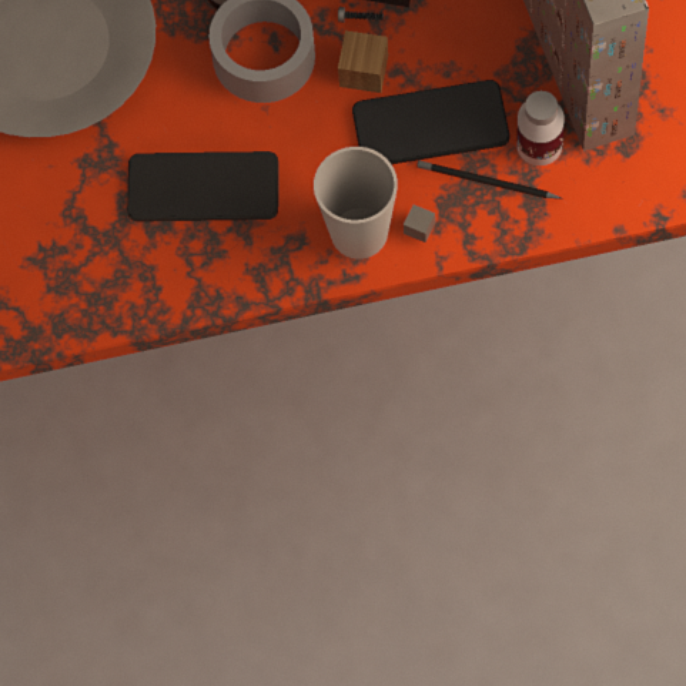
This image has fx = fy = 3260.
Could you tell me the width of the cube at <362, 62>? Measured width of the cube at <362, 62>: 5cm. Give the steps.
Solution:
Physical size = 5.0 cm (as stated)
No estimate is needed, so the answer is 5.0 cm.
